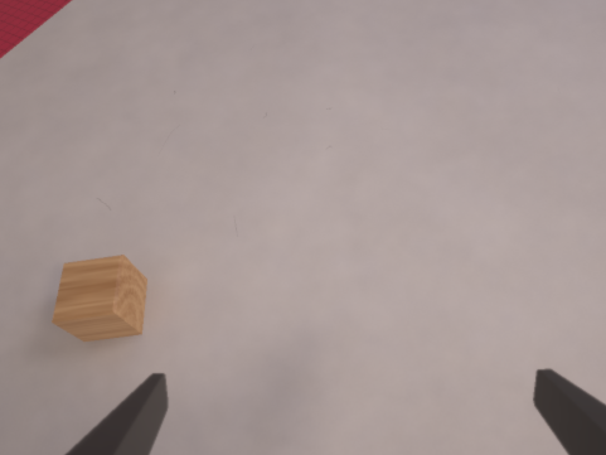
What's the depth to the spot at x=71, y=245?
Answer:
27.7 cm.
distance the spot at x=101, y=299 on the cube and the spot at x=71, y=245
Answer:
7.6 cm.
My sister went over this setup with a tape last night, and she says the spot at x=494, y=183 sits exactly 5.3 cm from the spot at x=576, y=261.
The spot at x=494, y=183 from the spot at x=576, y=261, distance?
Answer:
5.3 cm.
